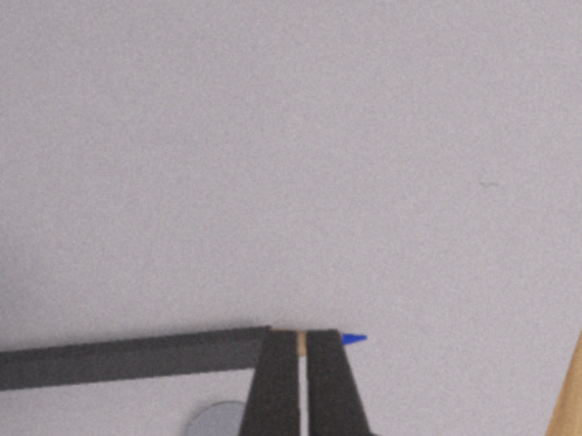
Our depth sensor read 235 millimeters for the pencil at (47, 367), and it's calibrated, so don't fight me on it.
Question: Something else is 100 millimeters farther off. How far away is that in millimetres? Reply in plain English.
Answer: Going by the figure you gave, it's 335 millimeters.

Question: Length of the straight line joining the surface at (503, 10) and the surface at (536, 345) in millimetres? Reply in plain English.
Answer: It comes to 99 millimeters.

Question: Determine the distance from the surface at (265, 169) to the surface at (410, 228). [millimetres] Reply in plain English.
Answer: I get 49 millimeters.

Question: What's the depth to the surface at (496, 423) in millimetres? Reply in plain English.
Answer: It's 221 millimeters away.

